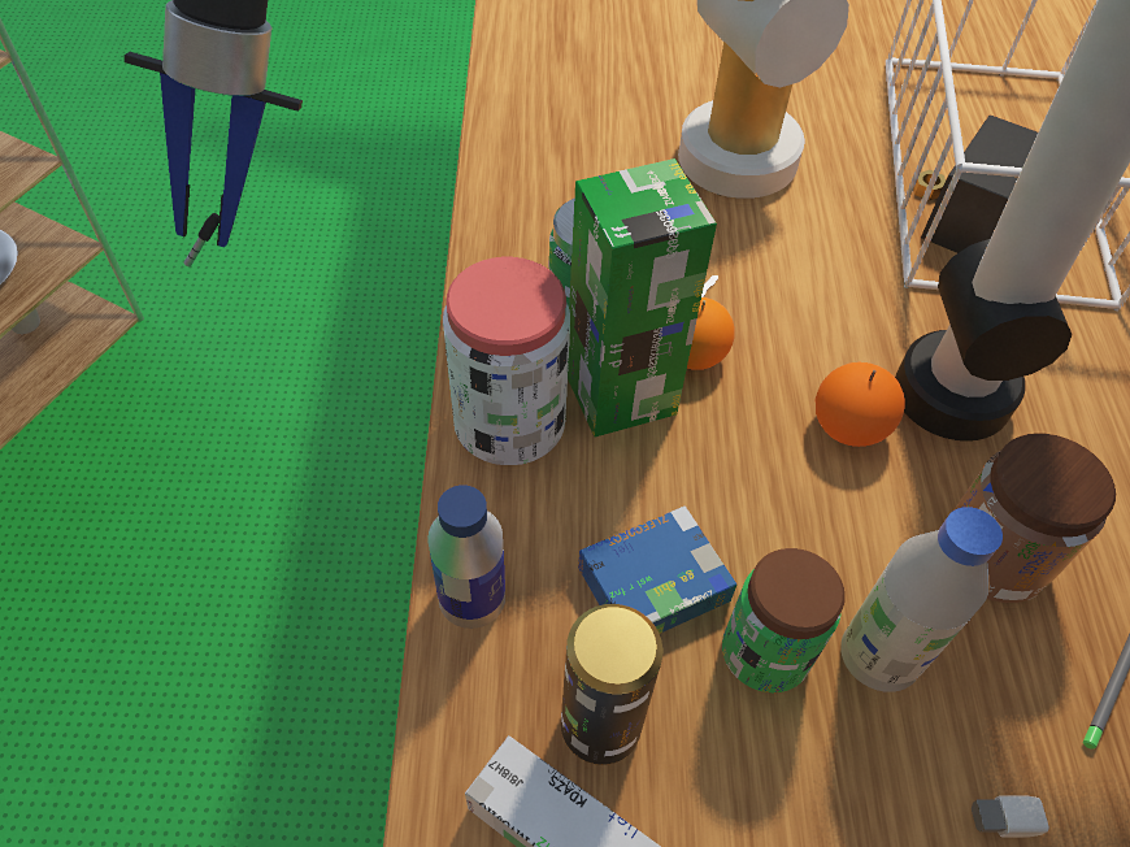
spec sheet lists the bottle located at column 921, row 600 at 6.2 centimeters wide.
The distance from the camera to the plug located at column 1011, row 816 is 67.7 centimeters.
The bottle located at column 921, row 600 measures 6.2 centimeters across.
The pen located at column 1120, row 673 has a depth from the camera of 74.6 centimeters.
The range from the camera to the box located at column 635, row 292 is 74.1 centimeters.
